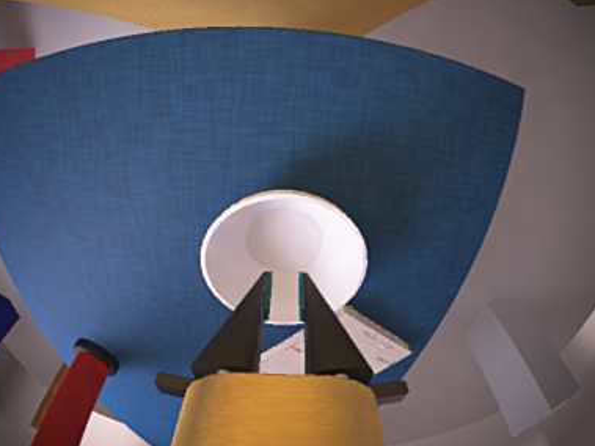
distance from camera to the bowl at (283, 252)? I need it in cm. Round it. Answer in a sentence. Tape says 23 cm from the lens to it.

That's 23 cm.

